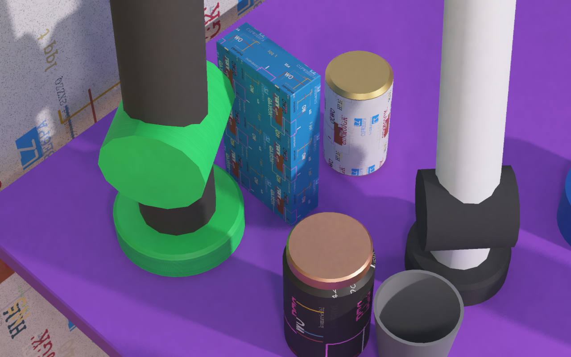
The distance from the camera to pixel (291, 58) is 1.039 meters.
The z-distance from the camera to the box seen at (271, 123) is 1.062 meters.
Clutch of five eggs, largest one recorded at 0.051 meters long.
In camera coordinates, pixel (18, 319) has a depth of 1.394 meters.
